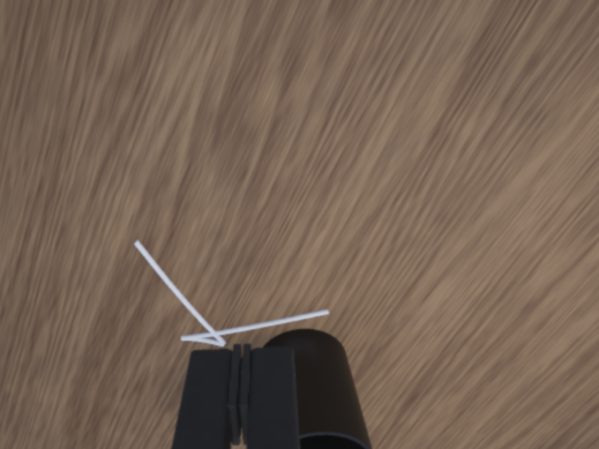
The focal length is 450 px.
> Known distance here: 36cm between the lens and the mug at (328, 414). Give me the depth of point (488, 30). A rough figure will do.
34cm
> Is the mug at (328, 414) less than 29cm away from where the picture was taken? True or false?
false
